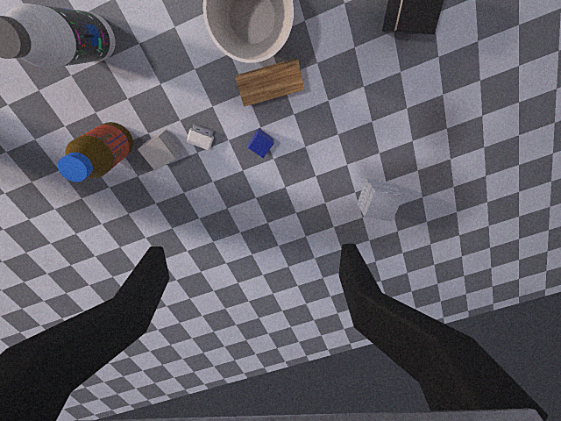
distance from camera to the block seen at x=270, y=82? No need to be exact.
38 cm, roughly.
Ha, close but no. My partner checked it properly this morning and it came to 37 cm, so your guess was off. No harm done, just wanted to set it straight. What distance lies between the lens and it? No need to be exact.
37 cm, going by the figure you gave.
